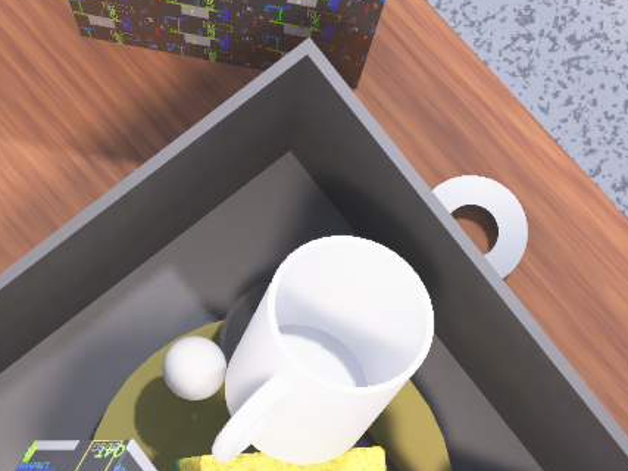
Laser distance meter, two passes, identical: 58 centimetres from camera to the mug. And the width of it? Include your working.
Depth = 58.0 cm (from the question)
Endpoints: (249, 326), (388, 399)
Size in pixels = √((388 − 249)² + (399 − 326)²) = 157 px
Focal length ≈ 1560 px
Physical size = depth × size in pixels ÷ focal length = 58.0 × 157 ÷ 1560 = 5.8 cm
